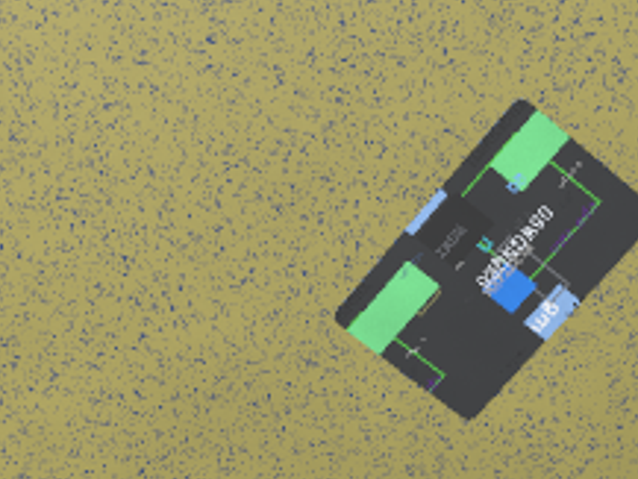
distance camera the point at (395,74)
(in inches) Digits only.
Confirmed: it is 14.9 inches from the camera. 14.9
